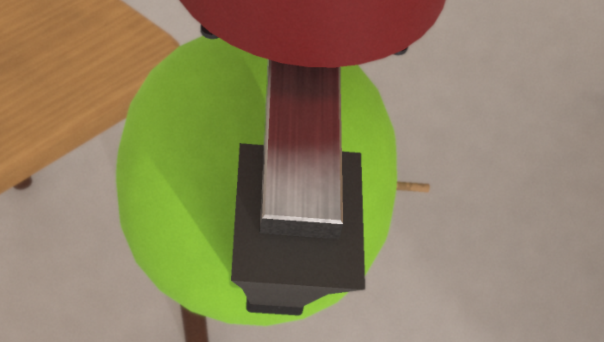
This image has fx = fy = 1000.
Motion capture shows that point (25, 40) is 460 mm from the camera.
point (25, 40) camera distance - 460 mm.
